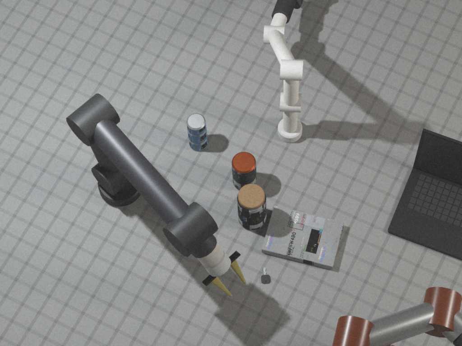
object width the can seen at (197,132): 0.05 meters
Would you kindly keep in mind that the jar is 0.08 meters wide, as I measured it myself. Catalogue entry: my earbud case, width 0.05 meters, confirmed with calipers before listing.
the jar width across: 0.08 meters
